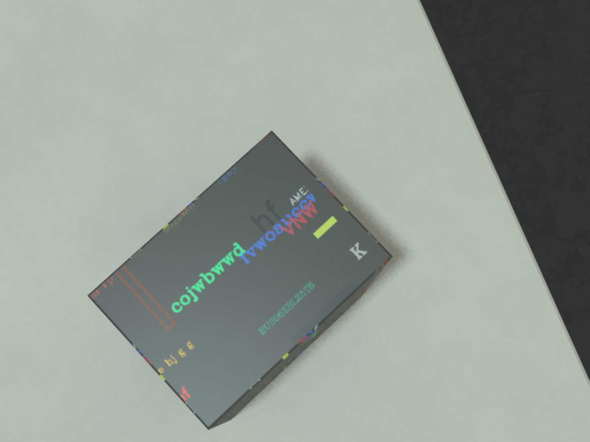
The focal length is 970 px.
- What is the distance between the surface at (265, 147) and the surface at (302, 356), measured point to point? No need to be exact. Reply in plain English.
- About 17 cm.
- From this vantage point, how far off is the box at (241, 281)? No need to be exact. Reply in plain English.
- Roughly 36 cm.
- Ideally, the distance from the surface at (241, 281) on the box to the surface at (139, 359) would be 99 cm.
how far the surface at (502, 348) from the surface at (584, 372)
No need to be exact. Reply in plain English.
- About 4 cm apart.
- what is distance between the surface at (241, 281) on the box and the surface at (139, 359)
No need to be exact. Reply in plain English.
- The distance is about 17 cm.
